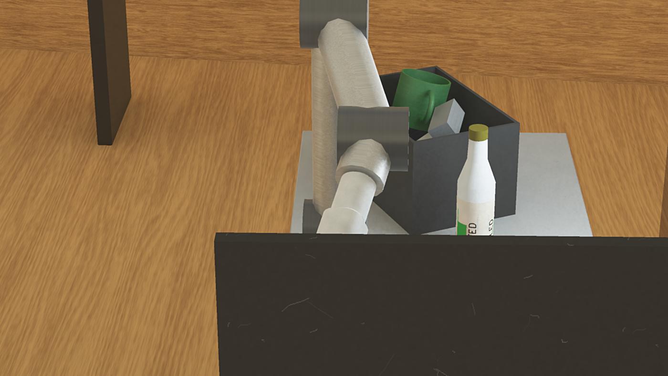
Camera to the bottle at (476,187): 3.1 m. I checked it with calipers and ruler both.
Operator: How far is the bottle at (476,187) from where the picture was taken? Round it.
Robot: Based on your figure, 3.1 m.
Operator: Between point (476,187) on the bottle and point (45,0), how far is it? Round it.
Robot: I get 4.6 m.
